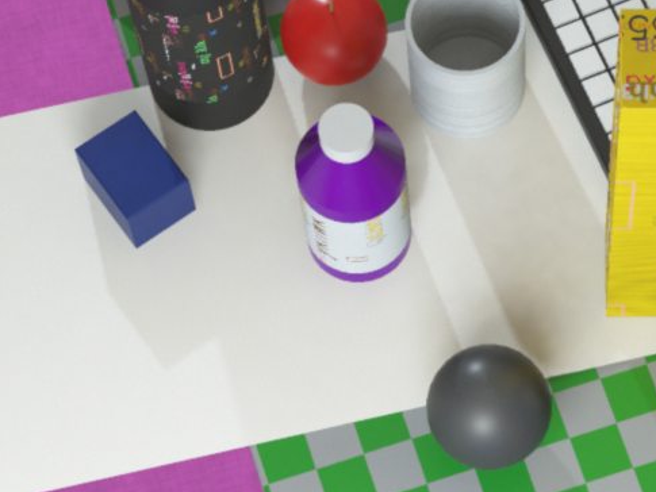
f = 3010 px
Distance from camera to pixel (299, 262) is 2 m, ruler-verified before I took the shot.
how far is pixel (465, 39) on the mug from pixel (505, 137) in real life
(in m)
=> 0.08
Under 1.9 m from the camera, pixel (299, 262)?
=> no
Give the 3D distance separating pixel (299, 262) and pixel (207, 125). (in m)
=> 0.12
